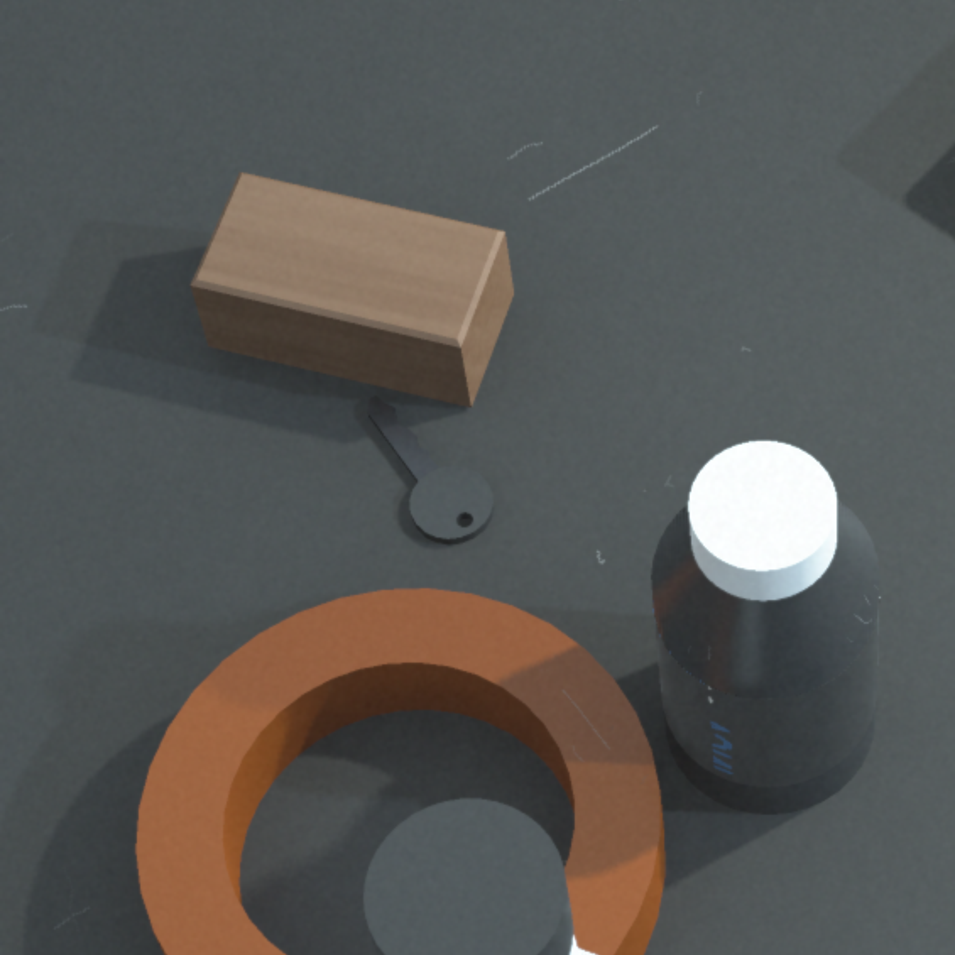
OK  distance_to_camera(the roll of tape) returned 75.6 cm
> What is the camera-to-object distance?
75.6 cm
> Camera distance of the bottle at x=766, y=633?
about 69.5 cm
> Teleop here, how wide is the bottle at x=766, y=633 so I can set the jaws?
about 4.6 cm
